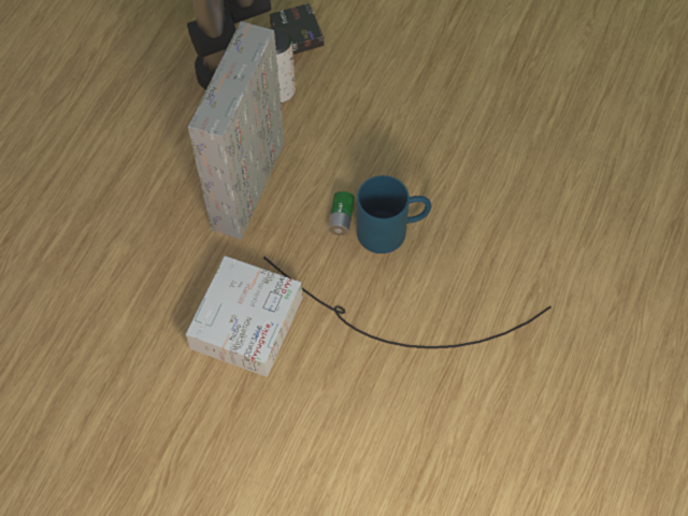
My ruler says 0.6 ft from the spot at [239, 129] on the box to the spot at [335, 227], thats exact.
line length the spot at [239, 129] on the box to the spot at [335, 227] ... 0.6 ft
